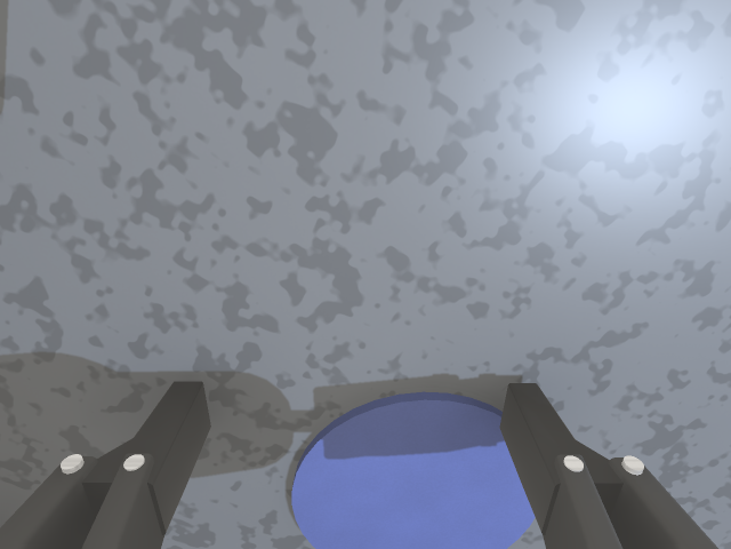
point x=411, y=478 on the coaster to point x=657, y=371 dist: 9.2 cm
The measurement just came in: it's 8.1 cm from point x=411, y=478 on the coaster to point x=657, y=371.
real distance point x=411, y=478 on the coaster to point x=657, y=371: 8.1 cm
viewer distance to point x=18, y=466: 13.5 cm
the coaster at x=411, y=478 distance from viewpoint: 13.8 cm
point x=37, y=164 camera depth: 9.8 cm
